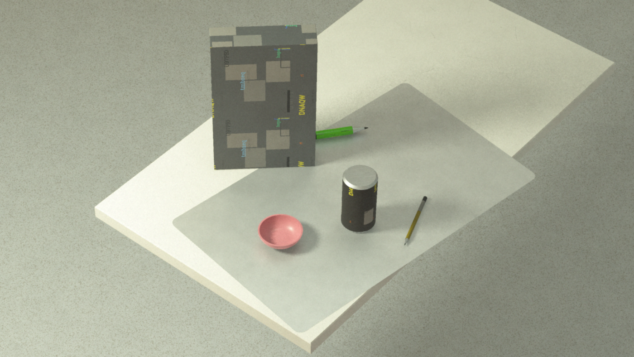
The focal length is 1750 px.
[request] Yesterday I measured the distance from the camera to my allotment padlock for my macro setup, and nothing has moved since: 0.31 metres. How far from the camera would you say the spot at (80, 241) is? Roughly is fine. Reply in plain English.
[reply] 4.2 metres, roughly.
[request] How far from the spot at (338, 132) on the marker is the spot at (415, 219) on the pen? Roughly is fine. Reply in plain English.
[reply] ~0.3 metres
